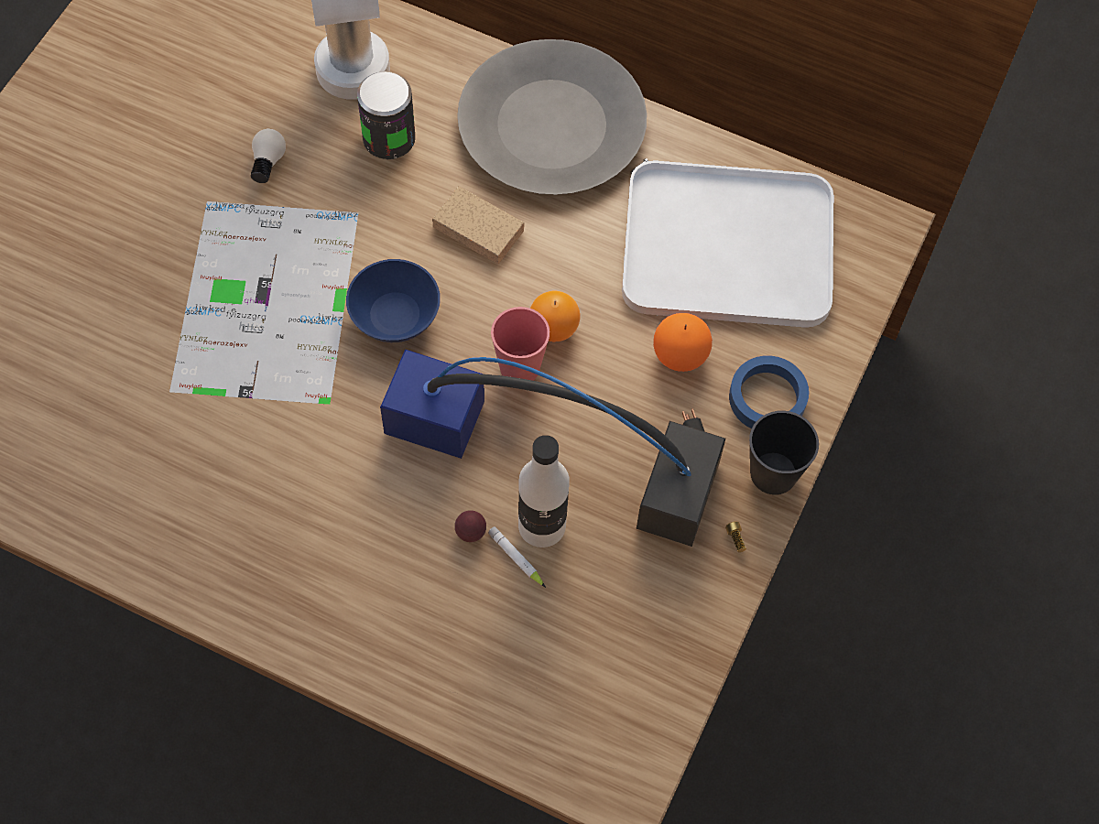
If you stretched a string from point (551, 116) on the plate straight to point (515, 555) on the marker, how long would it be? Around 0.67 m.
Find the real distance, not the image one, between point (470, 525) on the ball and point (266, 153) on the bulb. Around 0.62 m.
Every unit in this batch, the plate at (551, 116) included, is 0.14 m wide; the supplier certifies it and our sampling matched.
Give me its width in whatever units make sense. 0.14 m.
